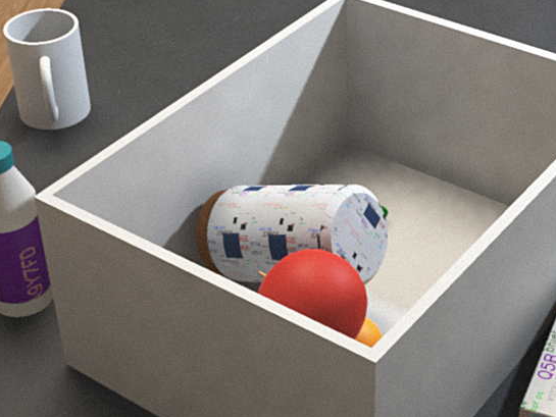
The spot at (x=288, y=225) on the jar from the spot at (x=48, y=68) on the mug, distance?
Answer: About 37.6 cm, straight-line.
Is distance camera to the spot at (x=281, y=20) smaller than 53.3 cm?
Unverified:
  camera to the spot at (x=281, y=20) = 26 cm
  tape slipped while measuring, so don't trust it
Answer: No
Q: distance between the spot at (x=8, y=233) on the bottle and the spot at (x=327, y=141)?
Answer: Close to 35.2 cm.
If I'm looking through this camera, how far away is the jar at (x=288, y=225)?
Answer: About 95.7 cm.
